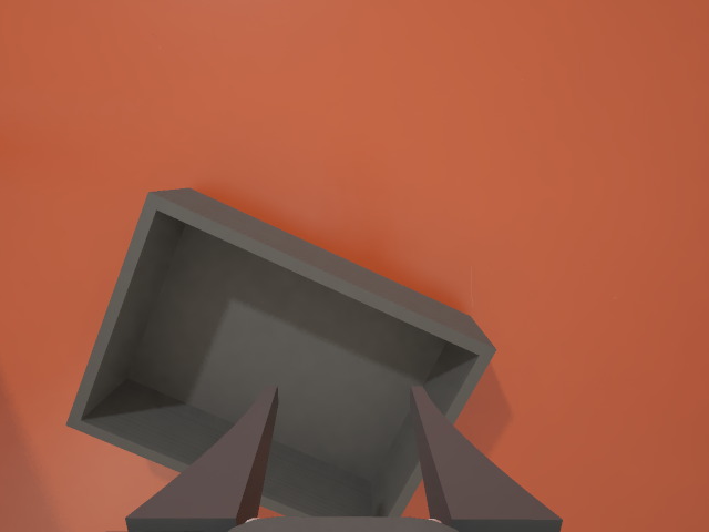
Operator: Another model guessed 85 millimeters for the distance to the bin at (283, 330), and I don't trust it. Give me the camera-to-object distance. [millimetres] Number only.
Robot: 262
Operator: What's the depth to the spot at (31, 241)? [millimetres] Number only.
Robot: 254
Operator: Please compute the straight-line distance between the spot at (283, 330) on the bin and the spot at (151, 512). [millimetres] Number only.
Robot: 171
